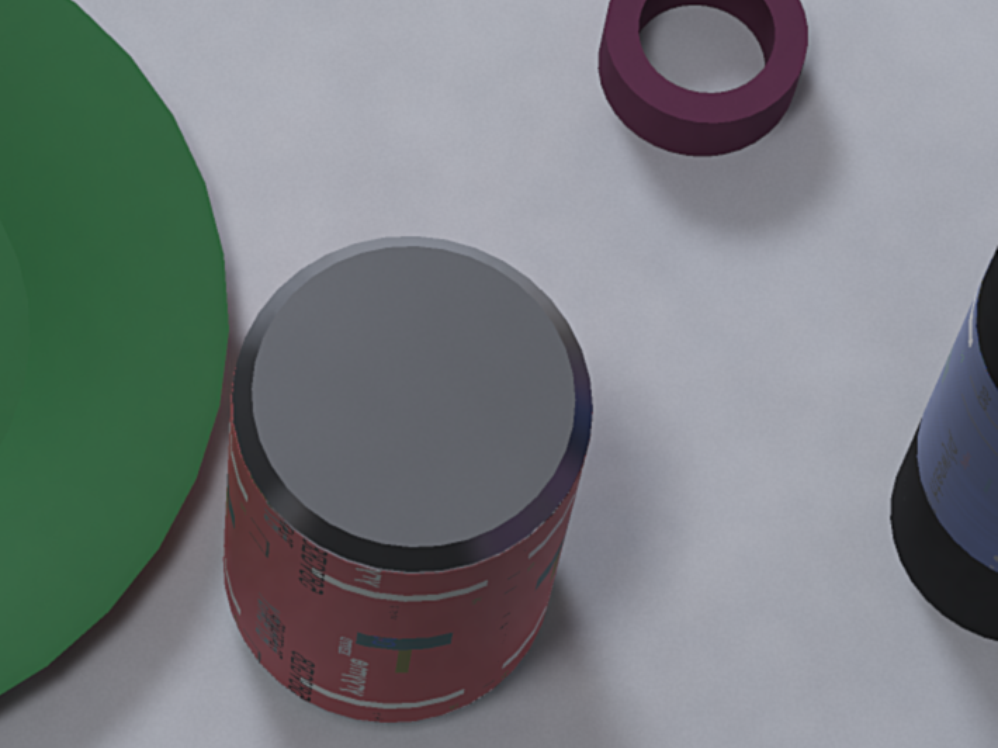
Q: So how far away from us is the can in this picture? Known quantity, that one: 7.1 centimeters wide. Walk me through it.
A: Real span: about 7.1 cm (as stated)
Edge pixels: (228, 459), (574, 500)
Apparent span = sqrt((574 - 228)^2 + (500 - 459)^2) = 348 px
Focal length: about 4520 px
Depth = focal length * real span / apparent span = 4520 * 7.1 / 348 = 92.2 cm
